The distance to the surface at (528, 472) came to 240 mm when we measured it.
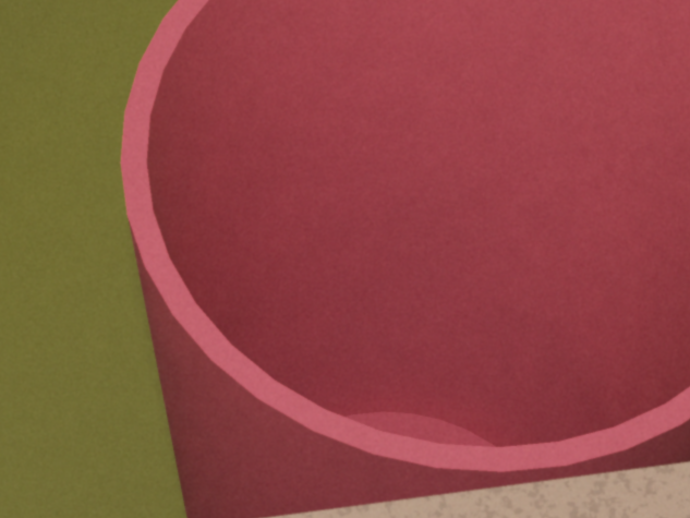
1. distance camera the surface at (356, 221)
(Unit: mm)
305 mm
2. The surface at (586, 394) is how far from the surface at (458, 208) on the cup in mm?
25 mm
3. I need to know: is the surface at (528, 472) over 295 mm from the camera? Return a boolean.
false
